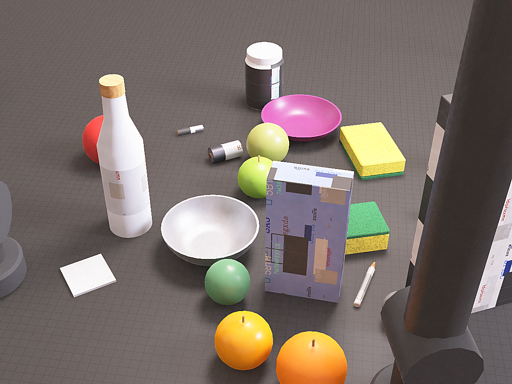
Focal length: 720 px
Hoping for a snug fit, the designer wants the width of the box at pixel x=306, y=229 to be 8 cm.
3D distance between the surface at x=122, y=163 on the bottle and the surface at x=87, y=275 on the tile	15 cm
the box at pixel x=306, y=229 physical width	10 cm
